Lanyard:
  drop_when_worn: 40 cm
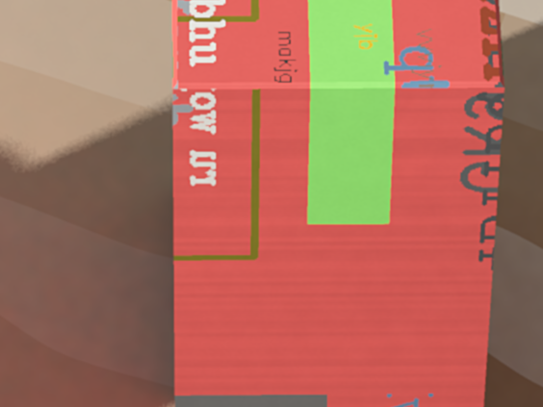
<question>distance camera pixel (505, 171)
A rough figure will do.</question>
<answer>117 cm</answer>
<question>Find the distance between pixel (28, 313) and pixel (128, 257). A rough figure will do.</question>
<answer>3 cm</answer>
